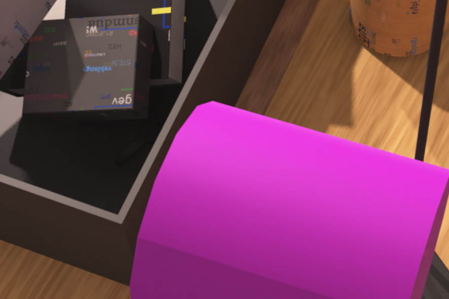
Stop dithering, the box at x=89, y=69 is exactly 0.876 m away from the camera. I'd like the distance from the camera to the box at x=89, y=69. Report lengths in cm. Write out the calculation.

Depth ≈ 87.6 cm (your figure)
Answer: 87.6 cm
